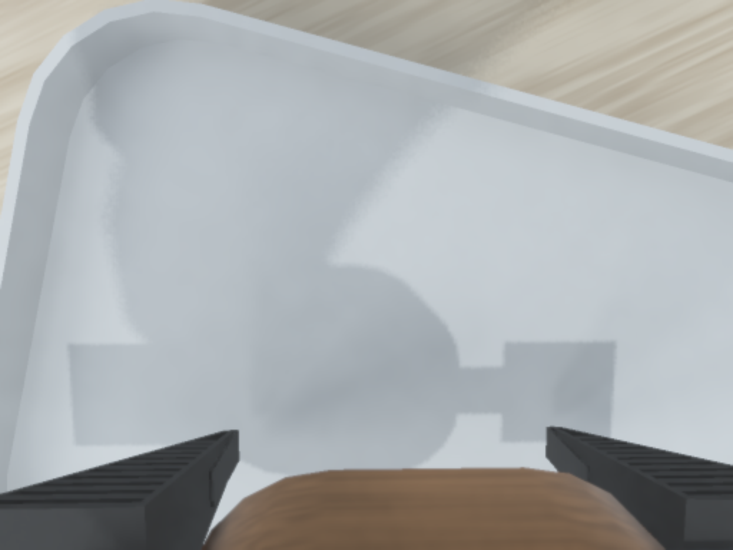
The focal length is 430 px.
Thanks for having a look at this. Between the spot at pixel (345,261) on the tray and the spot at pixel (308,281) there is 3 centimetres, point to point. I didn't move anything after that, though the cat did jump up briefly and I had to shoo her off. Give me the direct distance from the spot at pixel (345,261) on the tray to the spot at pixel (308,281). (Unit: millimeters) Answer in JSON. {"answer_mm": 30}
